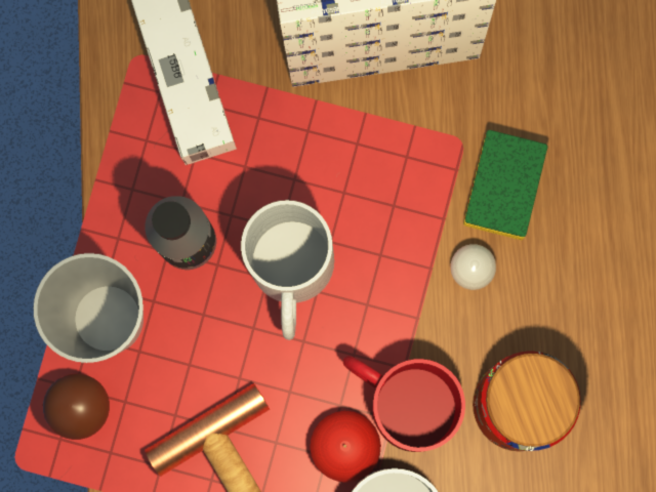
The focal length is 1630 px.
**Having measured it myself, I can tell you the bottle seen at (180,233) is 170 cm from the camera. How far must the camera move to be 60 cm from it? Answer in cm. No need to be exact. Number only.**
110

